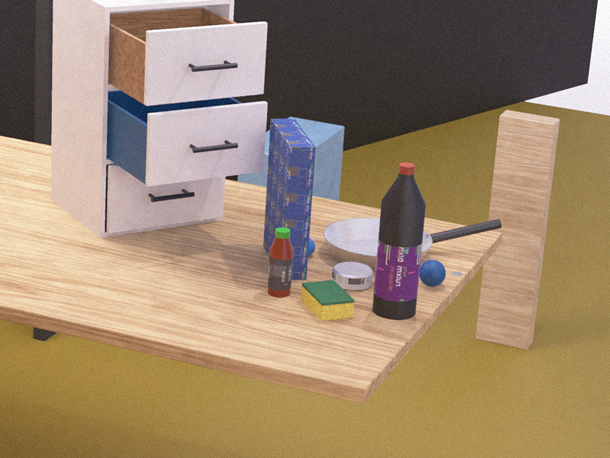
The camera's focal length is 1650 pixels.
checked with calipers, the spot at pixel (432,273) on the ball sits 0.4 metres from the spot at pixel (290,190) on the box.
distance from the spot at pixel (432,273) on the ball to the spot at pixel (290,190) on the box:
0.4 metres
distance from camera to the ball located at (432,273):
3.97 metres
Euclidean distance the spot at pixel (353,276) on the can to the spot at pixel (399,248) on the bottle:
0.23 metres
